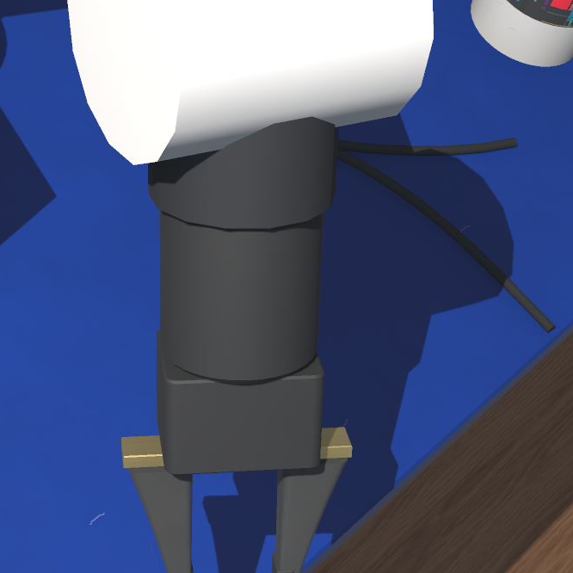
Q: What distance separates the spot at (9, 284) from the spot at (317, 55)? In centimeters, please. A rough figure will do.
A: 40 cm
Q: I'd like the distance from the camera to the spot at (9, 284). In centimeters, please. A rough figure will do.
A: 87 cm
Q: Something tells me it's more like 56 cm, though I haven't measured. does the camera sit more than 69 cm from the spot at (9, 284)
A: yes
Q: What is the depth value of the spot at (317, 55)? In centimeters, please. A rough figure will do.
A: 52 cm
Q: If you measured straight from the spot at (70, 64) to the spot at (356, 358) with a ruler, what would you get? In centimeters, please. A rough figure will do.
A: 28 cm
